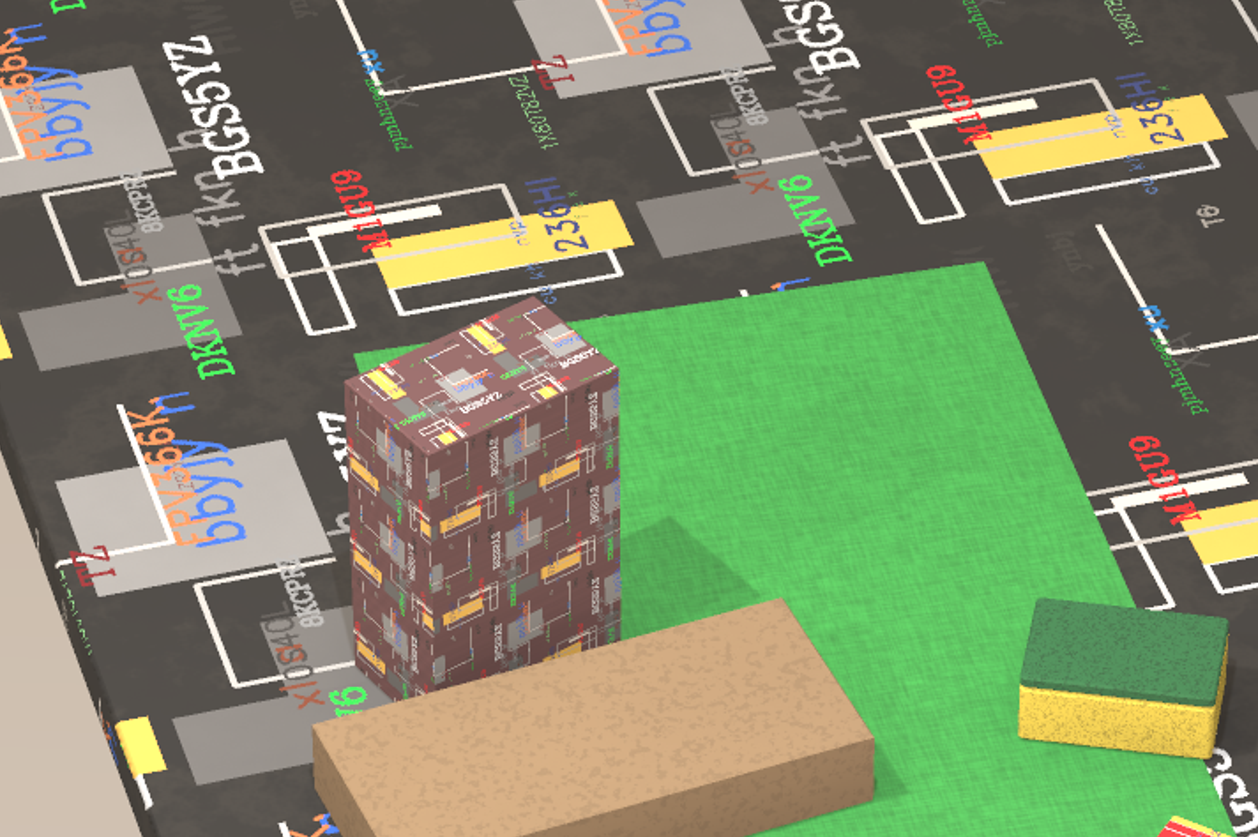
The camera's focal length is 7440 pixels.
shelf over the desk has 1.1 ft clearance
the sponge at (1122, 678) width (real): 0.3 ft.
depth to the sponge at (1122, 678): 10.6 ft.
